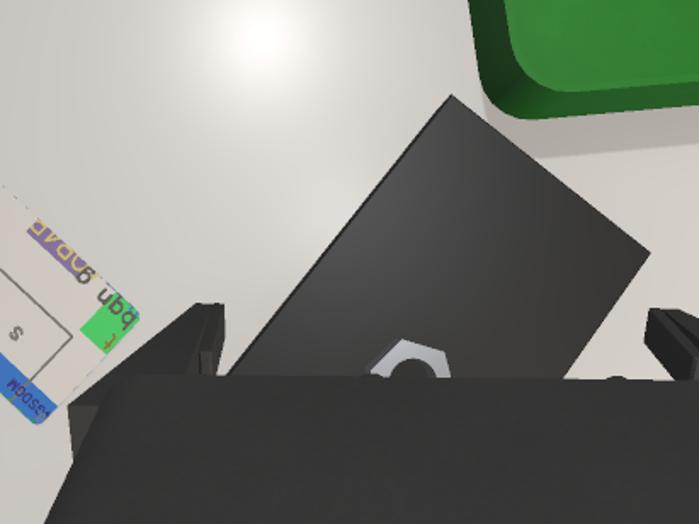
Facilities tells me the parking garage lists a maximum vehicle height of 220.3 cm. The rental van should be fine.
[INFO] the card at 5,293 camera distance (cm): 28.1
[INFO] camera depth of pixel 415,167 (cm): 28
